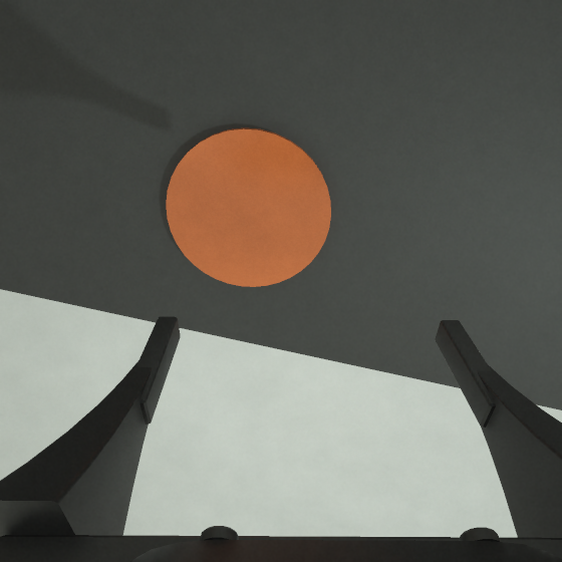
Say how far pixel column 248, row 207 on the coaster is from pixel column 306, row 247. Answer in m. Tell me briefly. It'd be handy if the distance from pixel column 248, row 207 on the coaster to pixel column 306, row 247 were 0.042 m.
Around 0.038 m, point to point.

